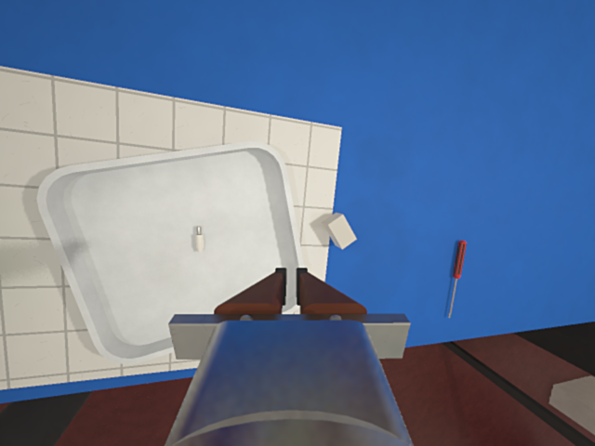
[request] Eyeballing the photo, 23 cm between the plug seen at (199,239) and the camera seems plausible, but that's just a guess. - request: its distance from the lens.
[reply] About 29.5 cm.
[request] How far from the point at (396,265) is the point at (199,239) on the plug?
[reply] Roughly 32.5 cm.
